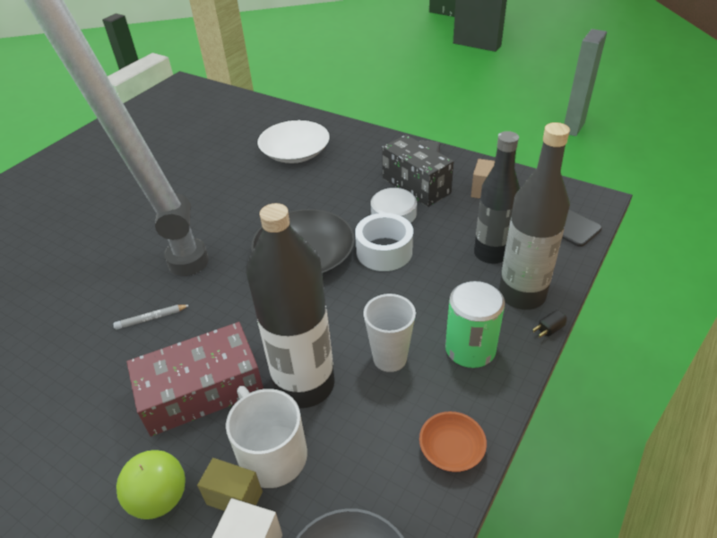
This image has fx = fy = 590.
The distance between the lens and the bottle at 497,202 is 925 millimetres.
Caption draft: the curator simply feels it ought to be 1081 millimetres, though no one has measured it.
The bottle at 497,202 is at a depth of 925 millimetres.
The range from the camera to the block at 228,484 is 690 millimetres.
